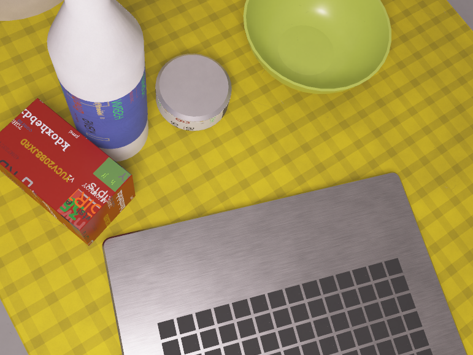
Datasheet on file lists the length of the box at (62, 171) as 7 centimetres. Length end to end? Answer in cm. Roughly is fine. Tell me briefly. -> 7 centimetres.
